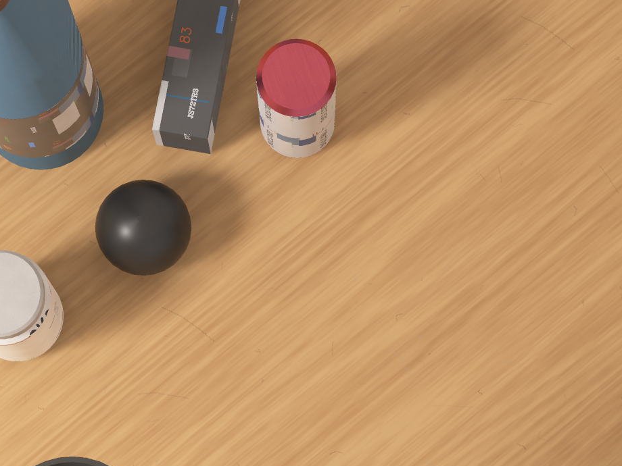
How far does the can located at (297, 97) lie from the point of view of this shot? 1.55 m
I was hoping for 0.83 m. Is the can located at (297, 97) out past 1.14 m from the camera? Yes
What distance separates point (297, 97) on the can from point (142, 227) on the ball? 0.15 m
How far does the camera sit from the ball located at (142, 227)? 1.6 m
